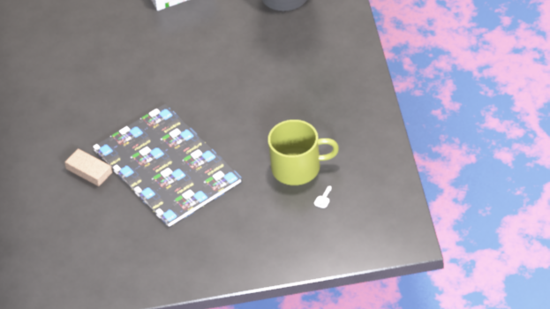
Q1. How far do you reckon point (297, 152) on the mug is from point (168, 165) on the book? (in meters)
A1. Around 0.24 metres.

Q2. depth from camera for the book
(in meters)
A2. Around 4.05 metres.

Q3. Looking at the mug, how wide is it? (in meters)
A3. Around 0.11 metres.

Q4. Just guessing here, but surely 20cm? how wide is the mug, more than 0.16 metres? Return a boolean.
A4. False

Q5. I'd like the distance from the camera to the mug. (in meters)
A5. Around 4.05 metres.

